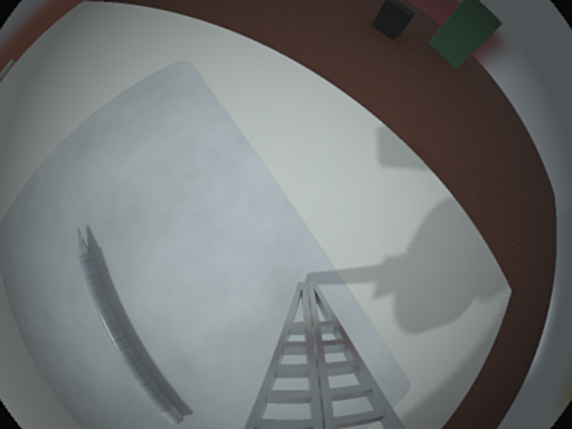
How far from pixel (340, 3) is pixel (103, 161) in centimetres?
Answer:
About 232.5 cm apart.
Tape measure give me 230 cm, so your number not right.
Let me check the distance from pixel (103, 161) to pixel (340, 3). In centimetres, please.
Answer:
I get 230 cm.
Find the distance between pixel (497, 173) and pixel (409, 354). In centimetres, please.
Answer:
It comes to 202.8 cm.
